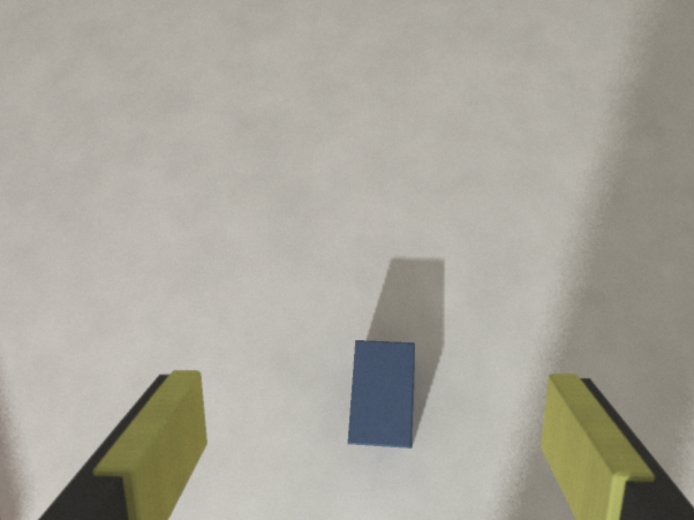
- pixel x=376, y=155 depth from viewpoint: 50.1 cm
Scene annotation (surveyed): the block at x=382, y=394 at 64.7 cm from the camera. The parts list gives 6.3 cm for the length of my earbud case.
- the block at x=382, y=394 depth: 64.7 cm
